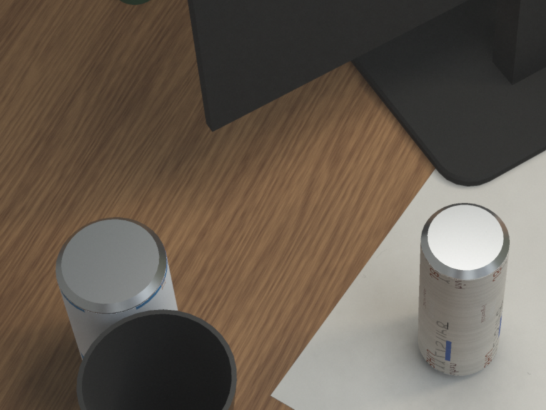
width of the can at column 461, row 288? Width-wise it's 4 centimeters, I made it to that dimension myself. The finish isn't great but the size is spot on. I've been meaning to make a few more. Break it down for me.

Physical size = 4.0 cm (given)
No estimate is needed, so the answer is 4.0 cm.
